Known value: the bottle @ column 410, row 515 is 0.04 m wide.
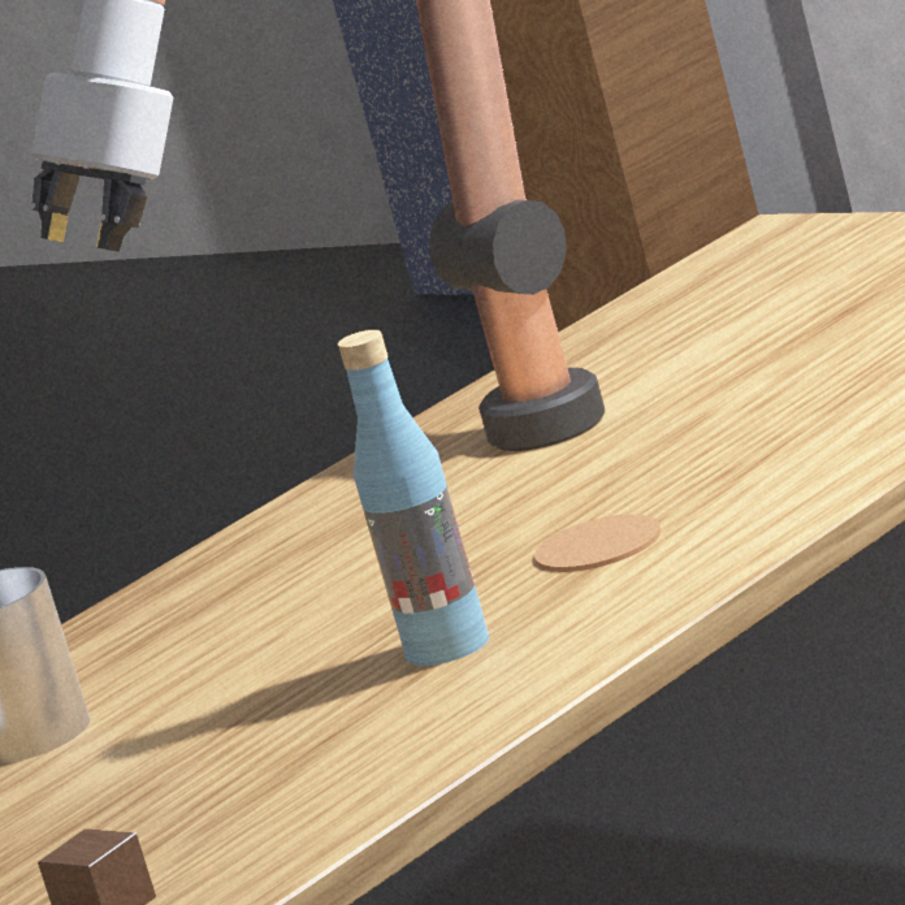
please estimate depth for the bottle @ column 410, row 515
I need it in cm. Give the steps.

True size ≈ 4.0 cm, as given
Edge pixels: (363, 508), (446, 485)
Size in pixels = √((446 − 363)² + (508 − 485)²) = 86 px
Focal length ≈ 4000 px
Distance from the camera = focal length × true size / size in pixels = 4000 × 4.0 / 86 = 186.0 cm
